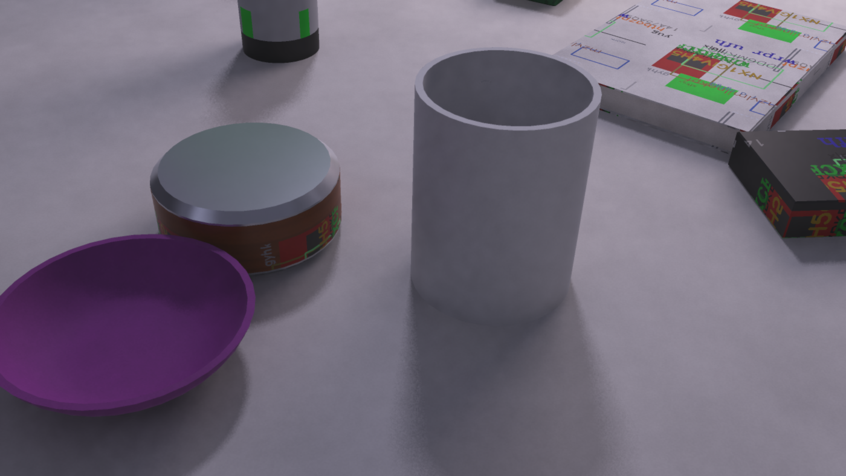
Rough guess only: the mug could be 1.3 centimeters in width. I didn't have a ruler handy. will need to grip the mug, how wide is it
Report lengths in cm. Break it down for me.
Distance ≈ 32.8 cm
Endpoints: (413, 171), (583, 200)
Size in pixels = √((583 − 413)² + (200 − 171)²) = 172 px
Focal length ≈ 830 px
Physical size = distance × size in pixels / focal length = 32.8 × 172 / 830 = 6.8 cm
